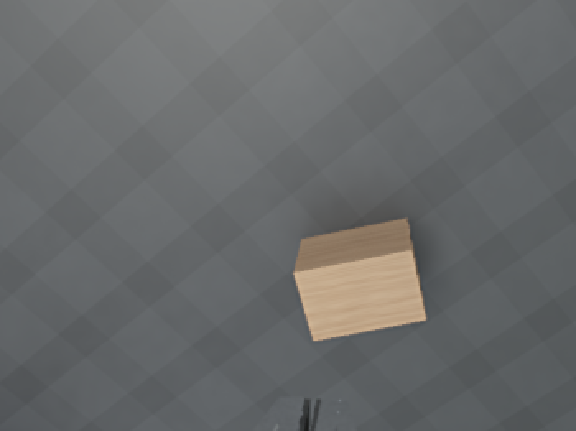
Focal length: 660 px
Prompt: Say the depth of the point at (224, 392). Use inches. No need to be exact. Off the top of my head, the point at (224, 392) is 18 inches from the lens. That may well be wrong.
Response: 14 inches.

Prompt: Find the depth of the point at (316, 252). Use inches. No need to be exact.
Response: 11 inches.

